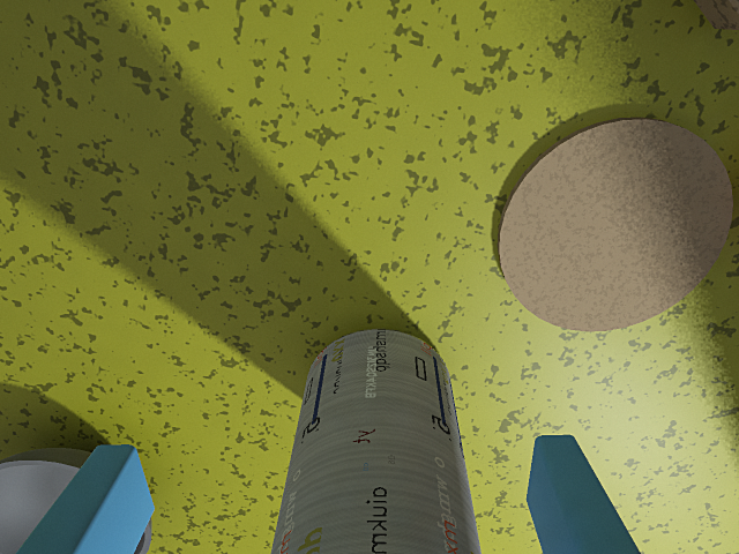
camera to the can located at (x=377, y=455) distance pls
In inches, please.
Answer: 6.2
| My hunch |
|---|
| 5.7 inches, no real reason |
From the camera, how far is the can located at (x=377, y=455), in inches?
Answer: 6.2
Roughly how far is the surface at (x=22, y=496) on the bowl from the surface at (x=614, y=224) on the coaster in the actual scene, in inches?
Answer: 12.3
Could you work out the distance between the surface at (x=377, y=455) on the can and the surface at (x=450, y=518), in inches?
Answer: 1.1
